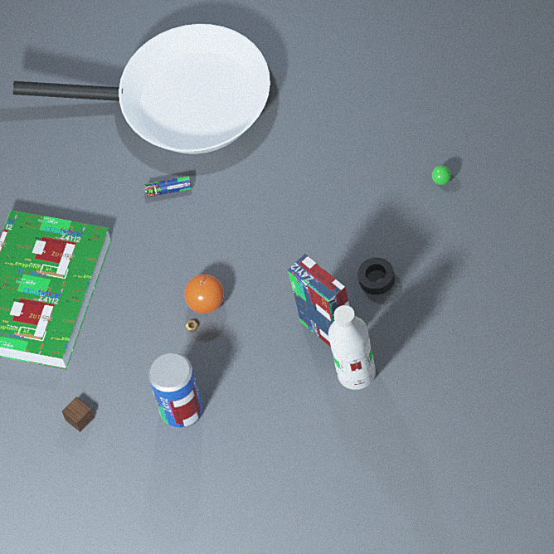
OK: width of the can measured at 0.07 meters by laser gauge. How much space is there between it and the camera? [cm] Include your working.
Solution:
Actual size ≈ 7.0 cm (given)
Edges: (154, 396), (197, 383)
Size in the image = √((197 - 154)² + (396 - 383)²) = 45 px
Focal length ≈ 3470 px
Distance from the camera = focal length · actual size / size in the image = 3470 · 7.0 / 45 = 539.8 cm
